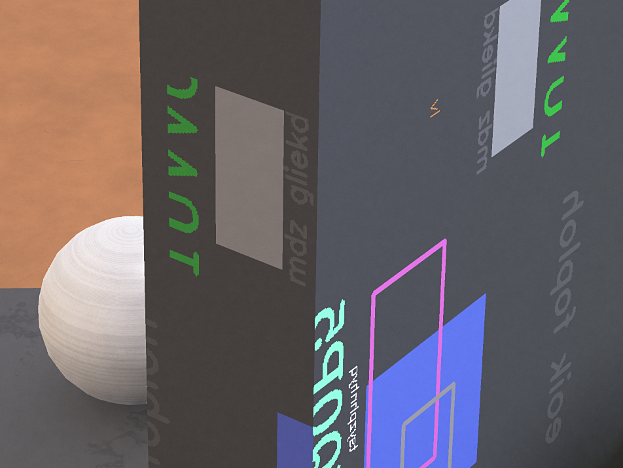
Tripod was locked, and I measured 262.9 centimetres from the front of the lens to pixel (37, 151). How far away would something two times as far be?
525.8 centimetres

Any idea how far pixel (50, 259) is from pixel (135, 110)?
~29.9 centimetres

